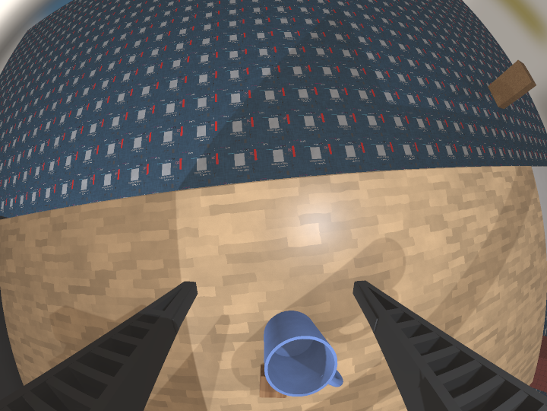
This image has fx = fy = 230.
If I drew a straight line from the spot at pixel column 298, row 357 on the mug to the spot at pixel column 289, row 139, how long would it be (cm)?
121.6 centimeters.

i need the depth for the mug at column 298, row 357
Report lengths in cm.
26.2 centimeters.

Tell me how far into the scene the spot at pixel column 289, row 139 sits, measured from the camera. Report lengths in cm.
132.7 centimeters.

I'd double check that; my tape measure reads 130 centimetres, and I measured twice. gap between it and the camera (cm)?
130 centimeters.

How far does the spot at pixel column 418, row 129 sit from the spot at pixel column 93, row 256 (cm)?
182.3 centimeters.

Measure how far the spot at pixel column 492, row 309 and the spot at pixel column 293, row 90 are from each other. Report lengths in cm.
147.5 centimeters.

